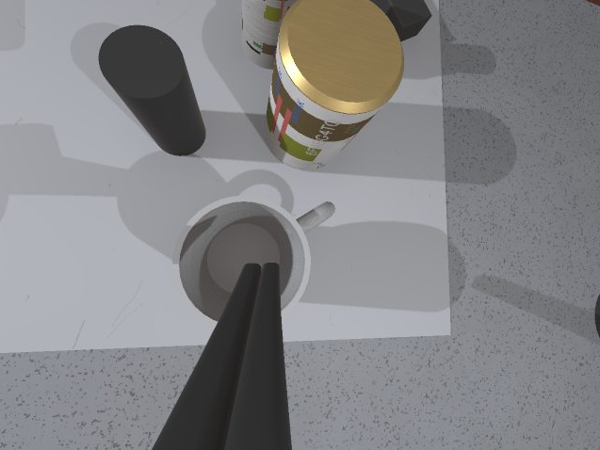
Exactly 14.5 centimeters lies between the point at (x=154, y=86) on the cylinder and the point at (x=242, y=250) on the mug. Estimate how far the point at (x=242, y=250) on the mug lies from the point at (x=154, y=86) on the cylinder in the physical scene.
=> 14.5 centimeters
